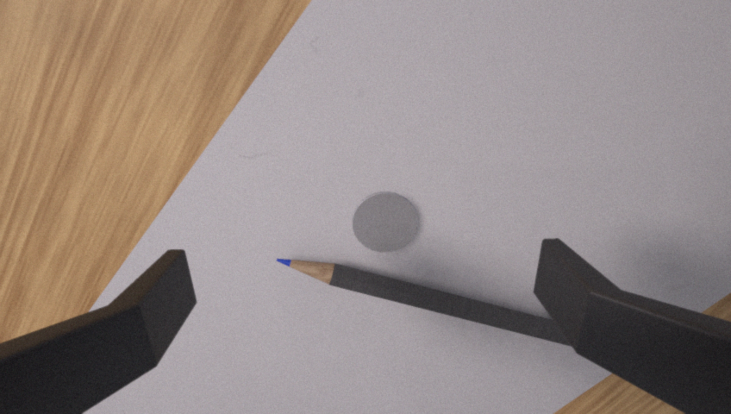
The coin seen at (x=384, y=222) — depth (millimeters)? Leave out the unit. 151
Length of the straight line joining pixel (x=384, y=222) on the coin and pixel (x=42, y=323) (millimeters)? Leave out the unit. 160
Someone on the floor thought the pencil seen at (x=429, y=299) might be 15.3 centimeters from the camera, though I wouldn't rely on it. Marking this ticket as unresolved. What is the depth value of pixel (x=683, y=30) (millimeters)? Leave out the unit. 127
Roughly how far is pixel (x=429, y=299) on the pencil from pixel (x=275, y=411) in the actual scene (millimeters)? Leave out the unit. 103
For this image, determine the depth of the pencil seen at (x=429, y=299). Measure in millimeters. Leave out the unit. 156
